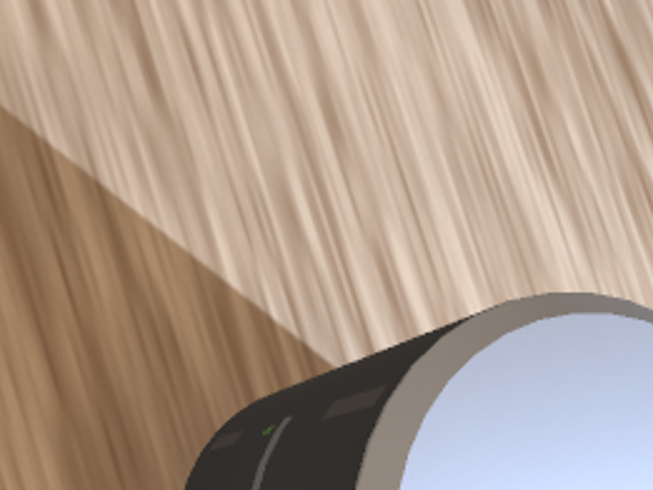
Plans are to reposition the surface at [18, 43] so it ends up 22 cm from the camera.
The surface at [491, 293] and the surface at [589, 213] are 3.9 cm apart.
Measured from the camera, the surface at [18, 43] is 24.7 cm away.
